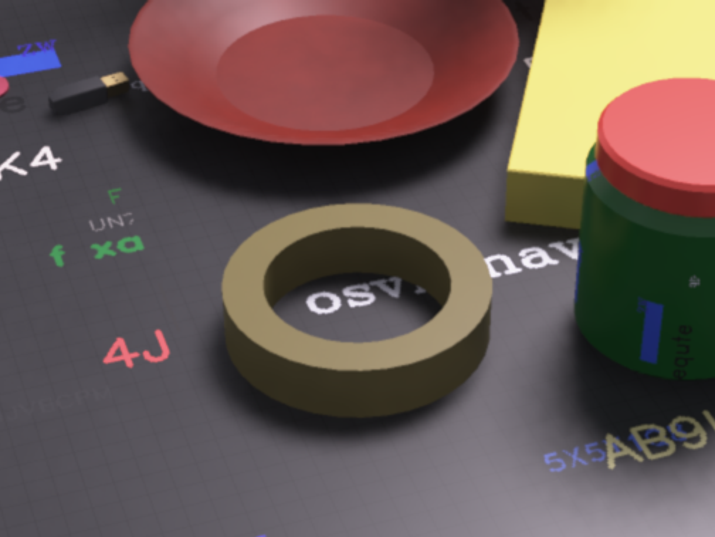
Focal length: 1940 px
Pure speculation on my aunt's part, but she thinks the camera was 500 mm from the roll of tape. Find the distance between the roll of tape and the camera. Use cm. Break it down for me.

True span: about 10.5 cm
Edge pixels: (223, 310), (490, 310)
Span in pixels = 490 - 223 = 267 px
Depth = focal length * true span / span in pixels = 1940 * 10.5 / 267 = 76.3 cm
